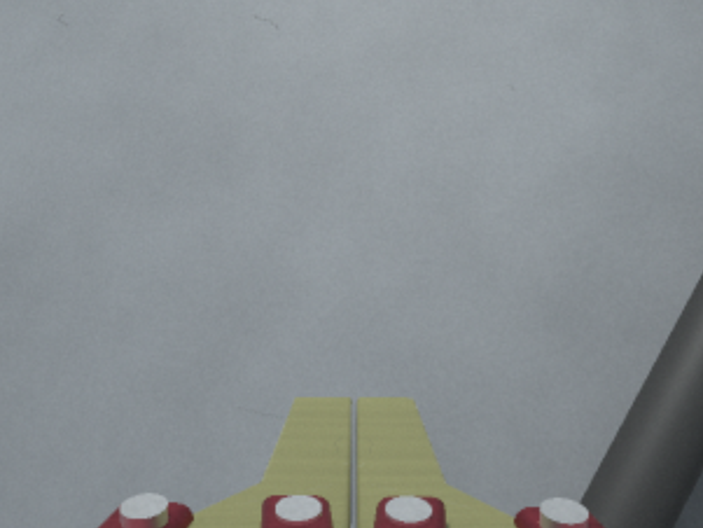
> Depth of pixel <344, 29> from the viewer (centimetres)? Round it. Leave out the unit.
14
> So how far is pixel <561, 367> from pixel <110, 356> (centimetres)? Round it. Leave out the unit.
8
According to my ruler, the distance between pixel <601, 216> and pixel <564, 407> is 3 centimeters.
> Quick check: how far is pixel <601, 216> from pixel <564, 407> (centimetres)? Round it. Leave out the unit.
3
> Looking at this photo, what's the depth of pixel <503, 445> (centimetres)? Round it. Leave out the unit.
10
